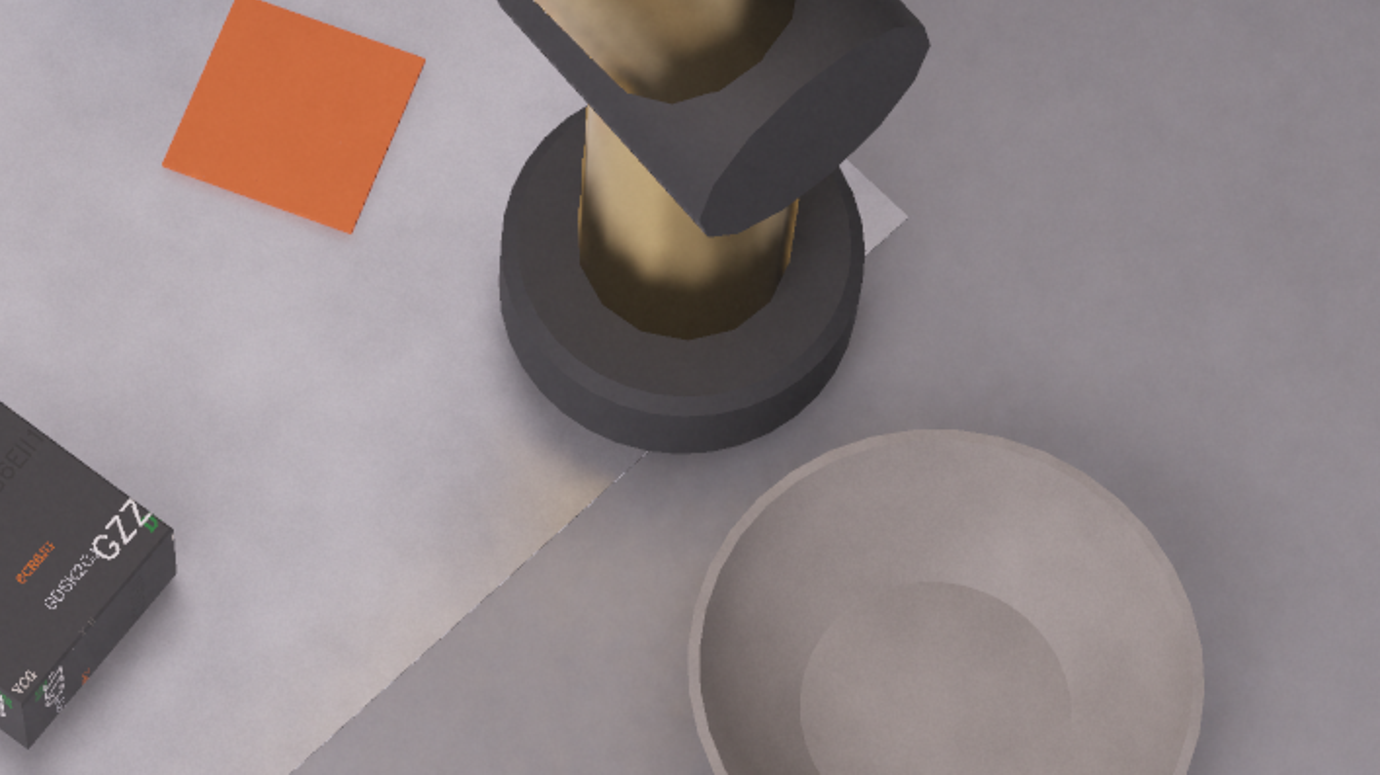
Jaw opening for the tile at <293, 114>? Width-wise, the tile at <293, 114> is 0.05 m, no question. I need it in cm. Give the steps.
Physical size ≈ 5.0 cm (from the question)
No estimate is needed, so the answer is 5.0 cm.
